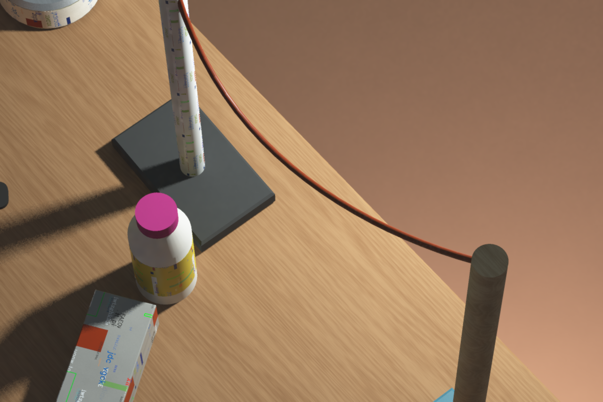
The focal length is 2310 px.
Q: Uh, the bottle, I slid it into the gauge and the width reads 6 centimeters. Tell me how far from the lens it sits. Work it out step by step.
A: Actual size = 6.0 cm (your figure)
Edges: (130, 253), (193, 243)
Size in the image = √((193 - 130)² + (253 - 243)²) = 64 px
Distance from the camera = focal length · actual size / size in the image = 2310 · 6.0 / 64 = 216.6 cm
